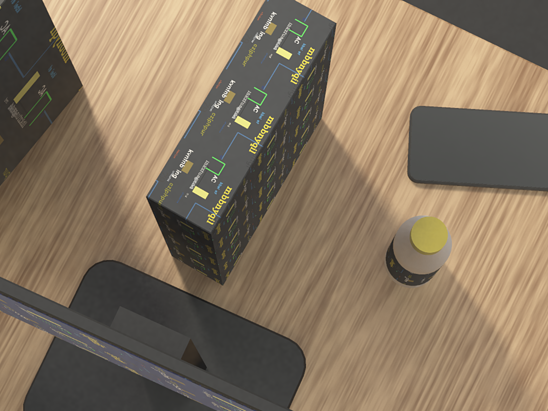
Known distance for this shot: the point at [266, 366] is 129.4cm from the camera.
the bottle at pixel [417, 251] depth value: 118.2cm.
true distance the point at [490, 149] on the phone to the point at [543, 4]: 100.2cm.
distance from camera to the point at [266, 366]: 129.4cm.
